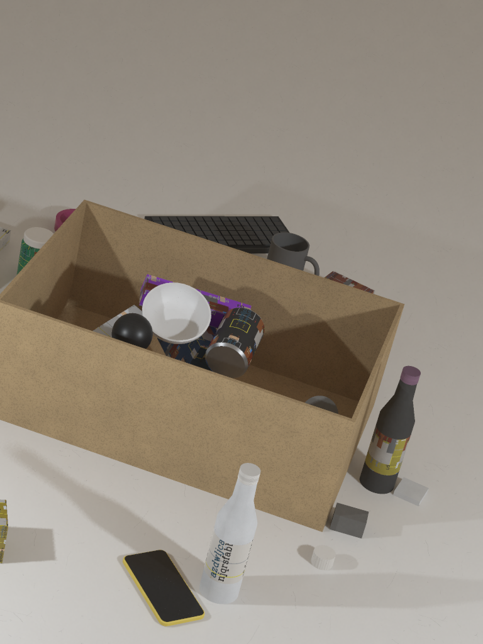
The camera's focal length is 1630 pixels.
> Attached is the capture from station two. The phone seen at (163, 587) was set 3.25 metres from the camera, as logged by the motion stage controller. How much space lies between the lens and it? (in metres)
3.25
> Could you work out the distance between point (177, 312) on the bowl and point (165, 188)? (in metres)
1.06
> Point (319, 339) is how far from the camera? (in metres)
3.92
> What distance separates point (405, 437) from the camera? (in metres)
3.6
